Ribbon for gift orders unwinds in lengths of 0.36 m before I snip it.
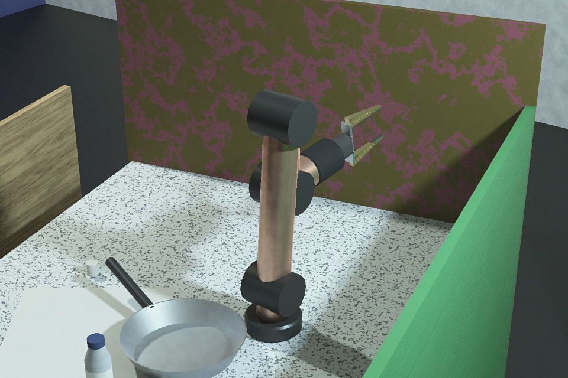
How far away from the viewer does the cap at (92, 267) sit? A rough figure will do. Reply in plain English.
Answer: The distance between the lens and the cap at (92, 267) is 2.2 m.
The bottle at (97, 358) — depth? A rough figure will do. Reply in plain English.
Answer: In camera coordinates, the bottle at (97, 358) has a depth of 1.7 m.
